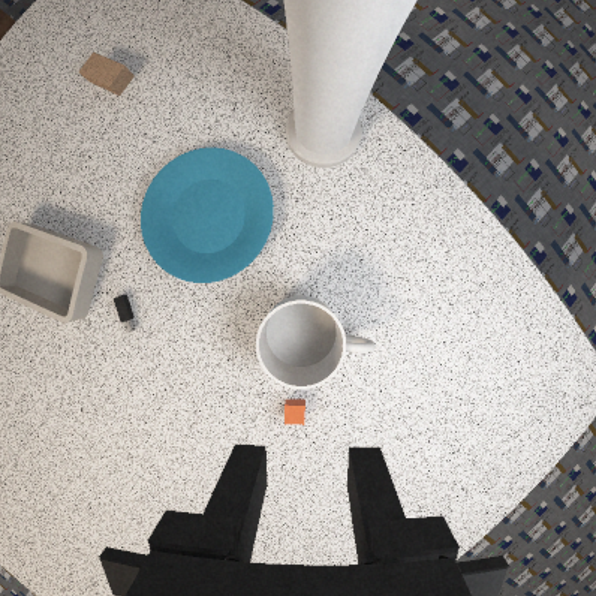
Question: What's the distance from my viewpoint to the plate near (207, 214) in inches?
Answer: 17.7

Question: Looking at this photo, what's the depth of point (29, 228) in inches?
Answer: 16.3

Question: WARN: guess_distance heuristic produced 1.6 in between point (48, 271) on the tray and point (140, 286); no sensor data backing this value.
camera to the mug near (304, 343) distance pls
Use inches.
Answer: 18

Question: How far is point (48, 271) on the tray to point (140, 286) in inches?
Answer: 5.7

